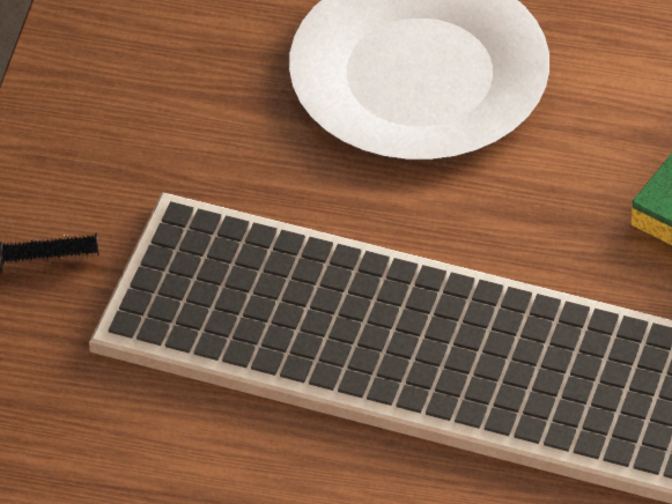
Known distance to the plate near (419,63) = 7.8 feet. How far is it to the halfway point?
Going by the figure you gave, it's 3.9 feet.

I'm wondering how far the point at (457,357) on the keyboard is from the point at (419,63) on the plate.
I get 0.8 feet.

